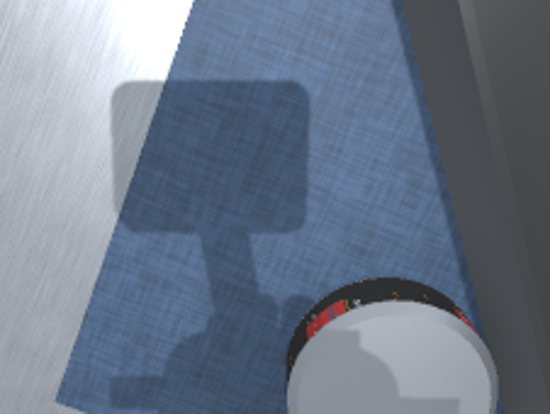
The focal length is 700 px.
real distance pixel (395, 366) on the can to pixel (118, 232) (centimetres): 12.7
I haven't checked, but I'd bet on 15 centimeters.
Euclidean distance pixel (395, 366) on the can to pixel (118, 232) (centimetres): 12.7
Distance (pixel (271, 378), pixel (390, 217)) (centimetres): 9
